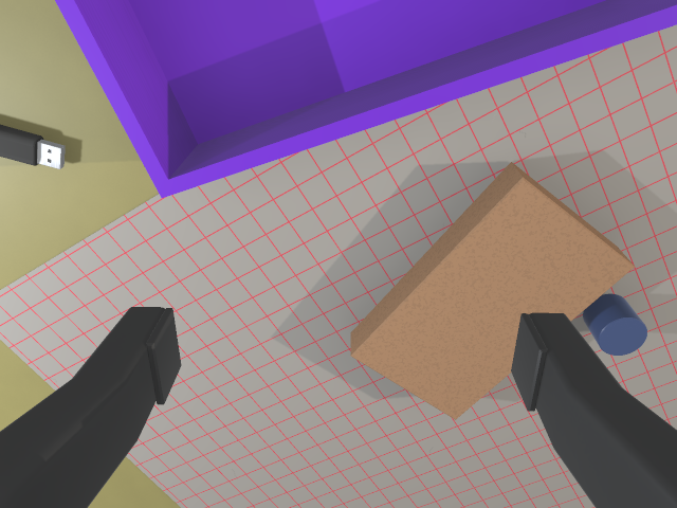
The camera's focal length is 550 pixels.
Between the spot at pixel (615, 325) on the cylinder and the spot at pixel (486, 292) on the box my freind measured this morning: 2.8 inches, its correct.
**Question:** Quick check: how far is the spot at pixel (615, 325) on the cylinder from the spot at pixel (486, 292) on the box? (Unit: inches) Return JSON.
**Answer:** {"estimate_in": 2.8}

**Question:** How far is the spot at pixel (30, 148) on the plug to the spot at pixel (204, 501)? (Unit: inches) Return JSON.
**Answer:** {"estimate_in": 10.6}

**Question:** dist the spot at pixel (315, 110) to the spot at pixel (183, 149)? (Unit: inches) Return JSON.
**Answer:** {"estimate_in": 2.5}

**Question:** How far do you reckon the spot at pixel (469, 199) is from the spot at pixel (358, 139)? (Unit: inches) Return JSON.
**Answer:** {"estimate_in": 2.5}

